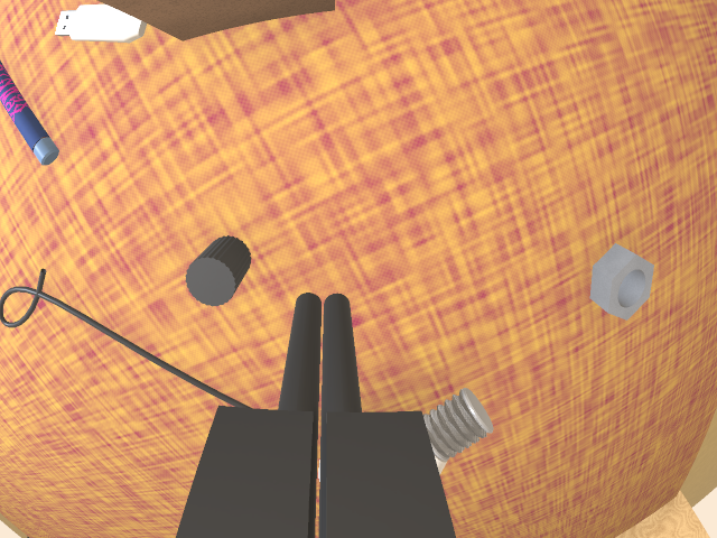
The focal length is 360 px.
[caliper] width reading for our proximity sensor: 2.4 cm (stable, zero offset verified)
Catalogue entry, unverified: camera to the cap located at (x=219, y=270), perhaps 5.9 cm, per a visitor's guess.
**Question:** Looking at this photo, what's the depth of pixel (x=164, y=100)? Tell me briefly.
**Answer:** Maybe 11.8 cm.

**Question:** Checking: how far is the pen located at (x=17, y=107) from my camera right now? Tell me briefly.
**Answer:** Maybe 9.9 cm.

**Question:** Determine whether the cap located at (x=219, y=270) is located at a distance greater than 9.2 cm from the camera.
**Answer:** yes

